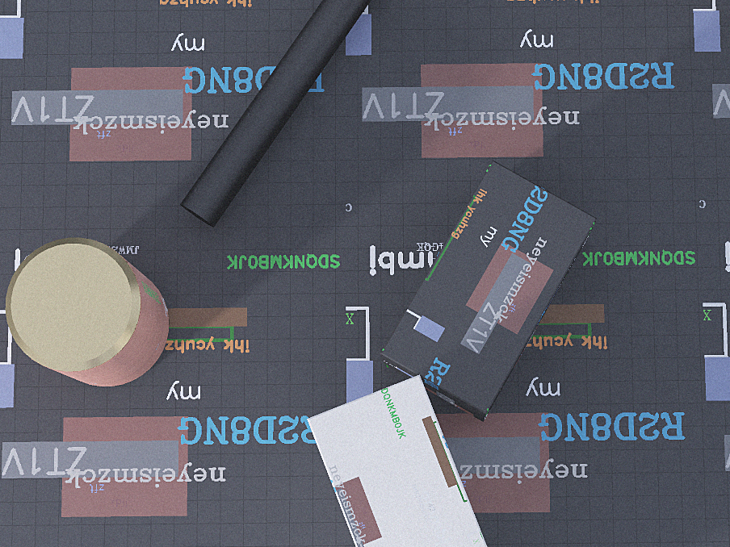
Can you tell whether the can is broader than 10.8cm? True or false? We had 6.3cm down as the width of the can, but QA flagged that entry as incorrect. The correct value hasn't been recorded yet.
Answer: false
